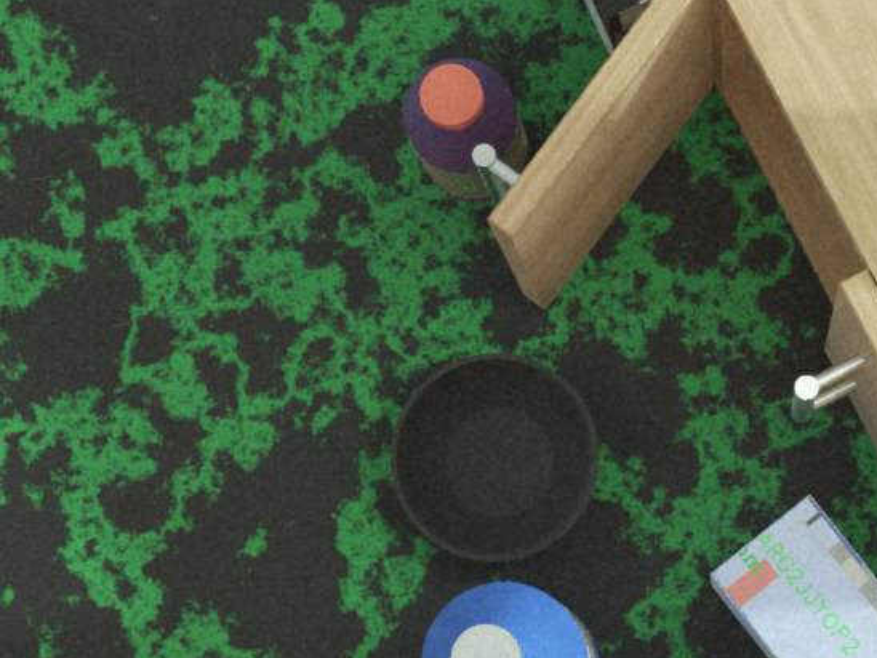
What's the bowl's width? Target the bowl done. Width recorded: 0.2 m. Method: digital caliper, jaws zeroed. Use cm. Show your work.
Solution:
True size ≈ 20.0 cm (given)
There's nothing to calculate: the width is 20.0 cm.
